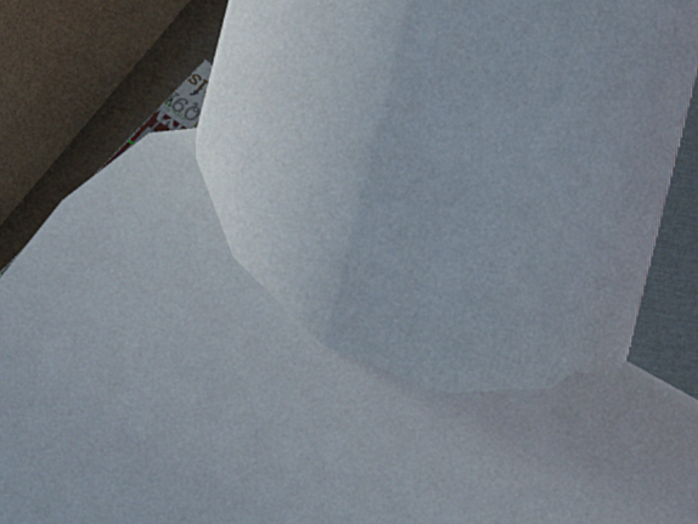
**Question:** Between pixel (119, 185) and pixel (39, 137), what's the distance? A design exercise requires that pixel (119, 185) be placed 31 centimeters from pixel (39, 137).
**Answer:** 41.1 centimeters

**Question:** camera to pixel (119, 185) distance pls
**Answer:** 15.5 centimeters

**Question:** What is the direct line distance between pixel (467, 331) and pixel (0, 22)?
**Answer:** 37 centimeters

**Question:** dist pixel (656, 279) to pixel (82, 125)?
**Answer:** 25.1 centimeters

